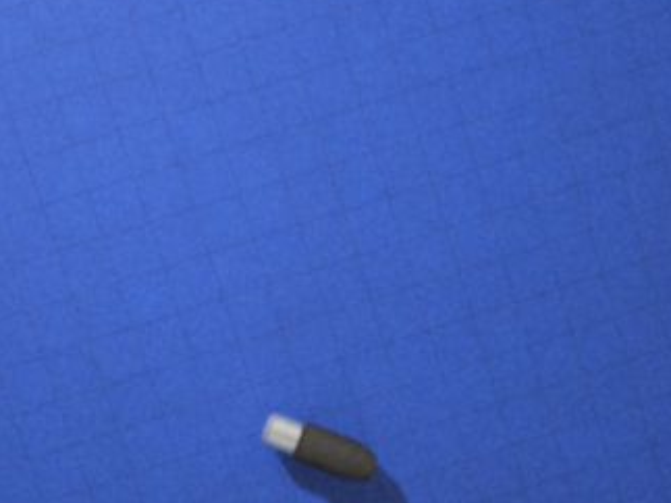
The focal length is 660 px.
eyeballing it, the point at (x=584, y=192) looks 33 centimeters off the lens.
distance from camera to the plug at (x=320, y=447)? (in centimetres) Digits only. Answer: 23.2
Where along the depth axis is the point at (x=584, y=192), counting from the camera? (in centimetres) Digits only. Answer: 26.1
